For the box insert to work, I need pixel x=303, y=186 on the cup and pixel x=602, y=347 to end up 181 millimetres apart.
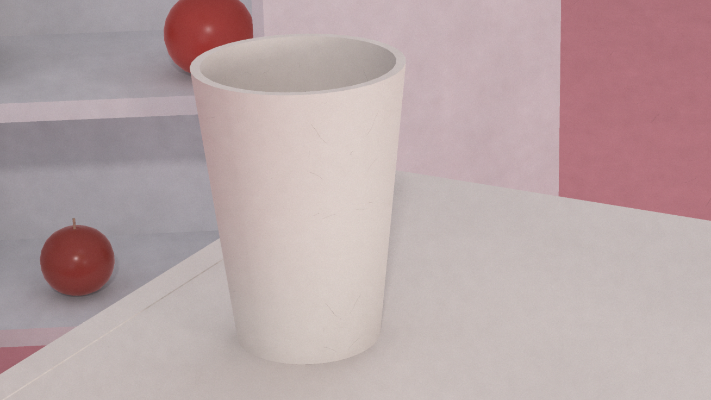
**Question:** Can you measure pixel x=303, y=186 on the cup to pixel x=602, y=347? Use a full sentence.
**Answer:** As the crow flies, pixel x=303, y=186 on the cup to pixel x=602, y=347 is 112 millimetres.

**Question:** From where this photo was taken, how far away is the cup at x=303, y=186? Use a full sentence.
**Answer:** The cup at x=303, y=186 is at a depth of 544 millimetres.

